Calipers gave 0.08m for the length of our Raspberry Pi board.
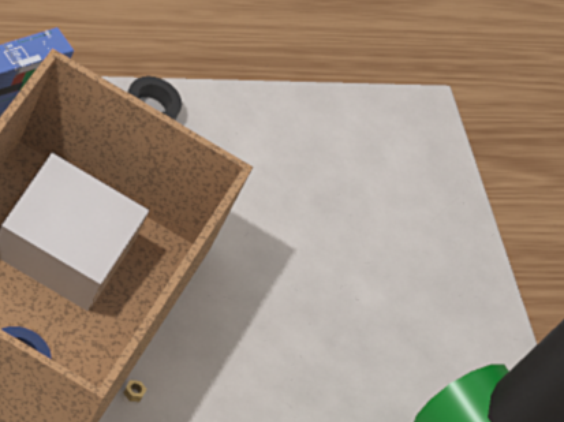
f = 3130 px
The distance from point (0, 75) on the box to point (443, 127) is 0.46m.
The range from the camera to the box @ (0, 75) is 2.7m.
